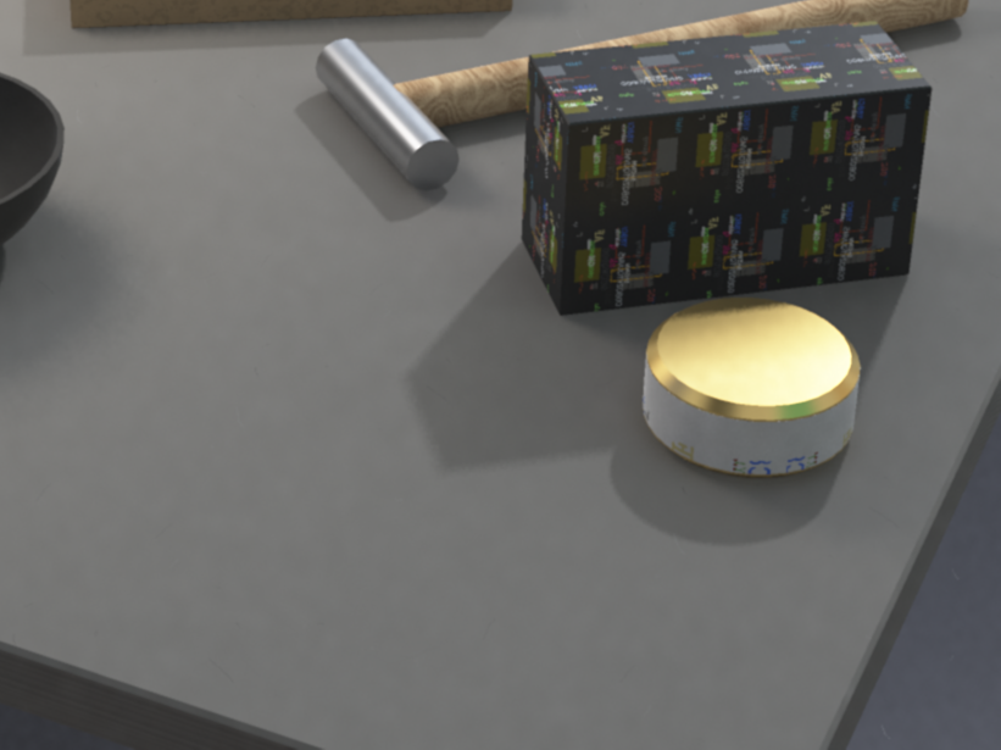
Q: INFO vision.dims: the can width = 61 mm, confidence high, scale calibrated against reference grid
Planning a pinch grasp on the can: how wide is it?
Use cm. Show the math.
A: Real size = 6.1 cm (your figure)
There's nothing to calculate: the width is 6.1 cm.
